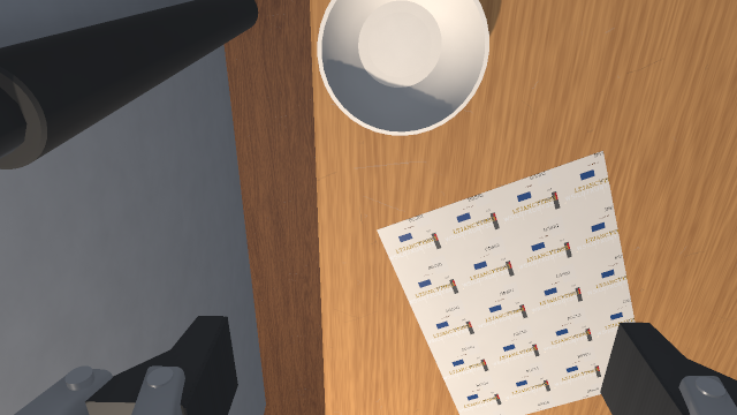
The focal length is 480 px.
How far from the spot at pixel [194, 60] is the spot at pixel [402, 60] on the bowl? That's roughly 492 millimeters.
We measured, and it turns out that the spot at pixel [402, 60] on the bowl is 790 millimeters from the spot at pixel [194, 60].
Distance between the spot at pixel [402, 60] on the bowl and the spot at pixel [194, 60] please 790 millimeters
